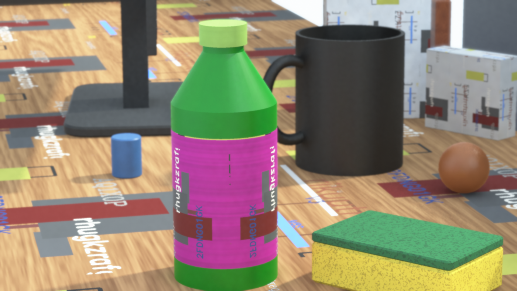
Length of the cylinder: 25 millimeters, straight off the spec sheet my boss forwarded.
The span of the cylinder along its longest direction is 25 millimeters.
